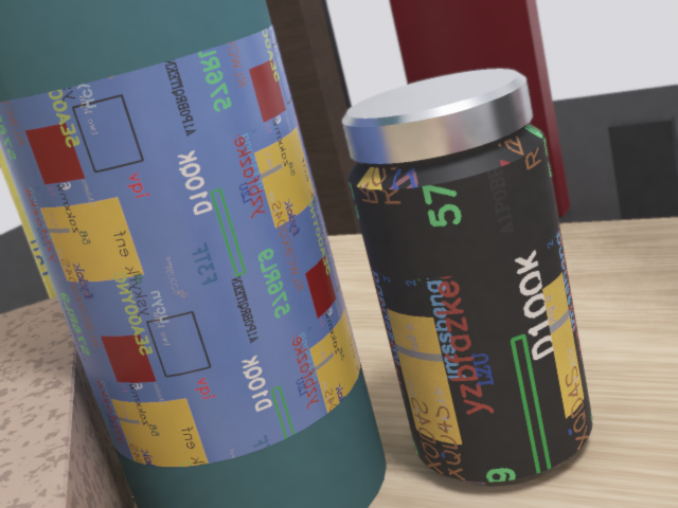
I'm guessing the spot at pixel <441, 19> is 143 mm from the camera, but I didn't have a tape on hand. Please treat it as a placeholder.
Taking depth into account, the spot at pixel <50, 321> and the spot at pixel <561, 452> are 198 mm apart.
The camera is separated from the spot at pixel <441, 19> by 3011 mm.
